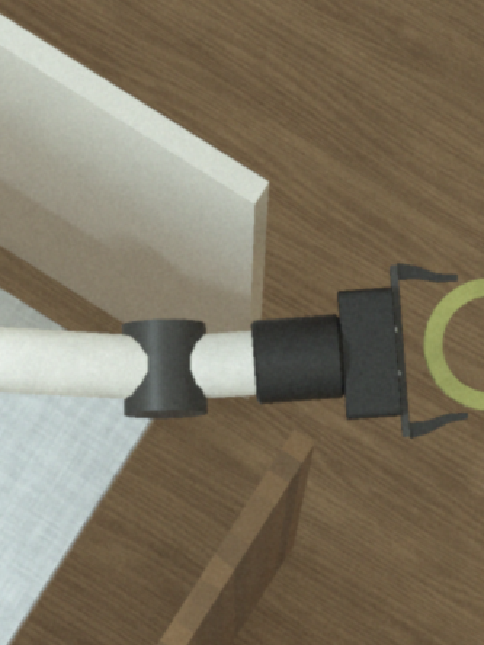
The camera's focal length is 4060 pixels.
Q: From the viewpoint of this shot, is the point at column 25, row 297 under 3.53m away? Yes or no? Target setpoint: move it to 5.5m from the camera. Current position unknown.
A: no
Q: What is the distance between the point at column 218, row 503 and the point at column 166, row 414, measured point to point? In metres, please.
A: about 1.19m
